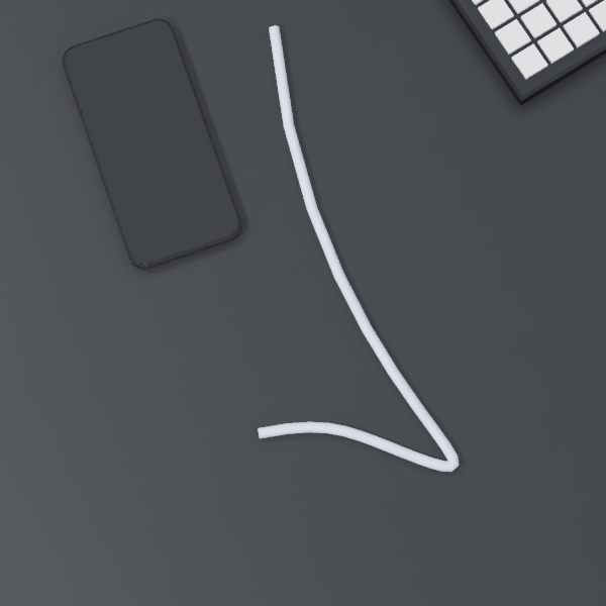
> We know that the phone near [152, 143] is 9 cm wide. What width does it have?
9 cm
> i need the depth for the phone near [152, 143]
246 cm
